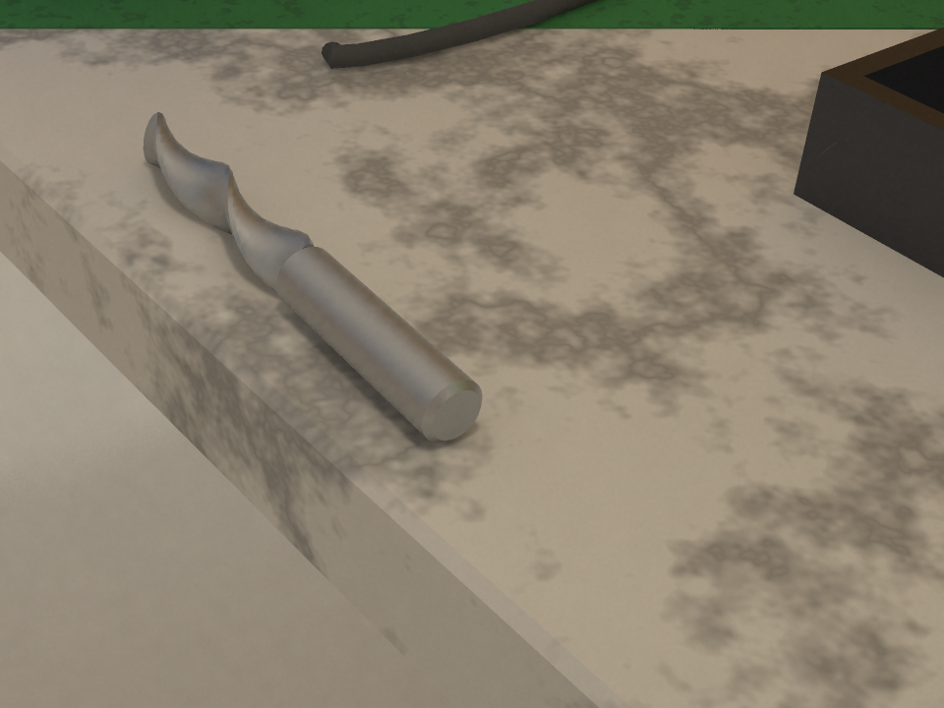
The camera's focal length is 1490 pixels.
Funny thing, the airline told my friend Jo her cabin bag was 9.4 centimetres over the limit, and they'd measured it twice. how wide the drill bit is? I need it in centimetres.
1.1

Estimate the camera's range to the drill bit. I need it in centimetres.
24.3

